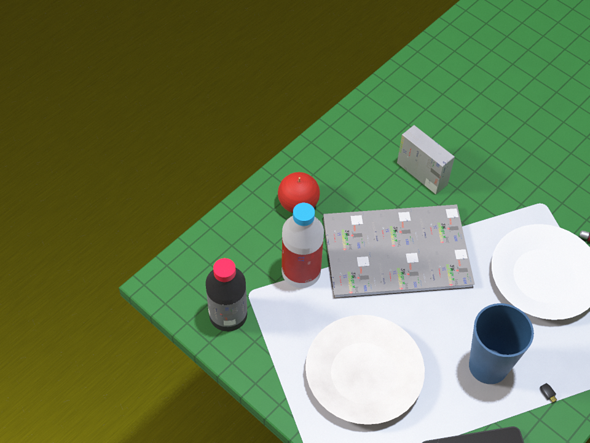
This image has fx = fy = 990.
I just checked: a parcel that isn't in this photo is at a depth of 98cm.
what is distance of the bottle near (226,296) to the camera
Approximately 136cm

